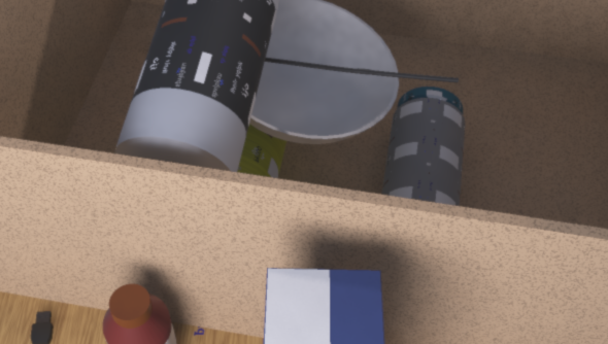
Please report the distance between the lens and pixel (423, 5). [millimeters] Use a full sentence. Pixel (423, 5) has a depth from the camera of 862 mm.
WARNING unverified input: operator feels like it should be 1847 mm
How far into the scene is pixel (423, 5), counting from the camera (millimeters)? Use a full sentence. Relative to the camera, pixel (423, 5) sits at a depth of 862 mm.
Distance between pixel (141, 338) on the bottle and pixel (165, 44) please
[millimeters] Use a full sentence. As the crow flies, pixel (141, 338) on the bottle to pixel (165, 44) is 217 mm.
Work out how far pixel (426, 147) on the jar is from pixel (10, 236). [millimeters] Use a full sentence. A string stretched from pixel (426, 147) on the jar to pixel (10, 236) would measure 360 mm.
